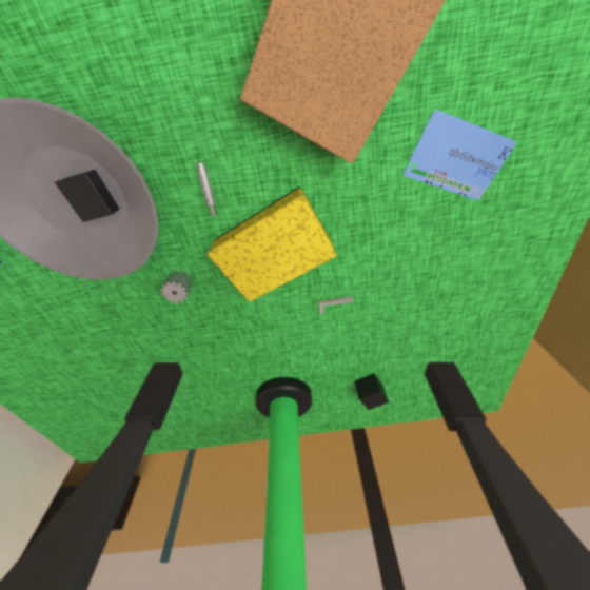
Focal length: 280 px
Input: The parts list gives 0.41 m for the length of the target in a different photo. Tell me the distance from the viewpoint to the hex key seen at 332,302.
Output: The depth at the hex key seen at 332,302 is 0.342 m.
